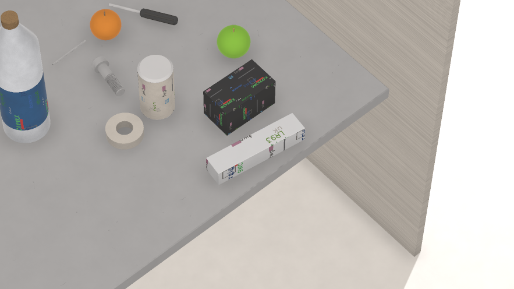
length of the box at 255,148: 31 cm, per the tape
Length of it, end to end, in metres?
0.31 metres
